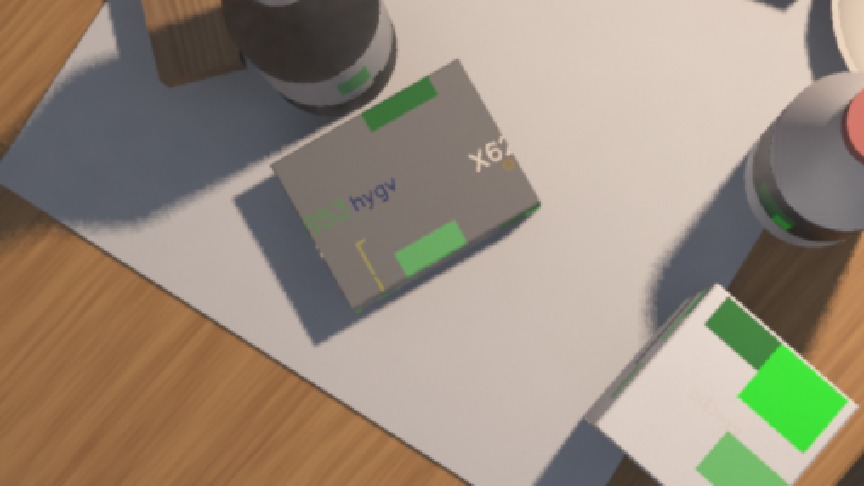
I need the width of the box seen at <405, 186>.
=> about 9.1 centimetres
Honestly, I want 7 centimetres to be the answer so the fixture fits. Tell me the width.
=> about 9.1 centimetres
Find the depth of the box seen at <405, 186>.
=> about 99.4 centimetres
